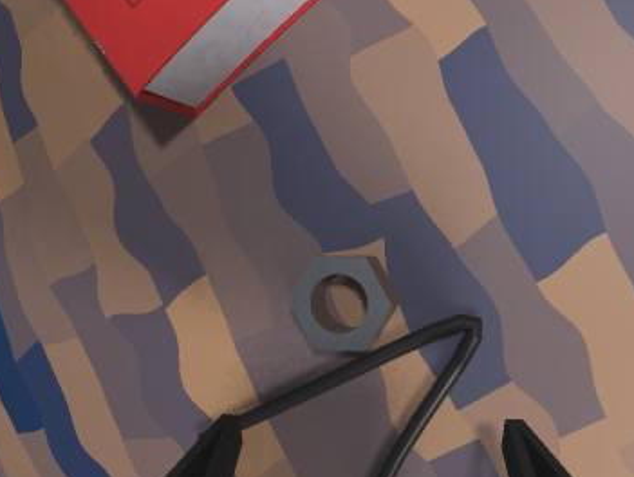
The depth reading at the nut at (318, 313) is 7 inches.
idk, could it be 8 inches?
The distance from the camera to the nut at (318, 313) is 7 inches.
